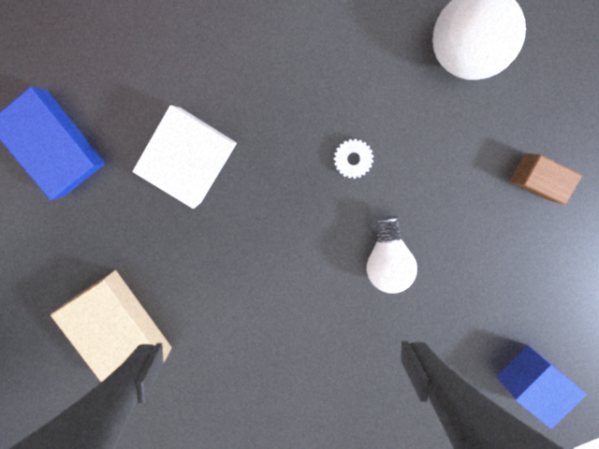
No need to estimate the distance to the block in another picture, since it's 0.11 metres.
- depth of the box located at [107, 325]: 0.37 metres
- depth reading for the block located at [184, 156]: 0.35 metres
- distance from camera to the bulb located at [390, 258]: 0.37 metres
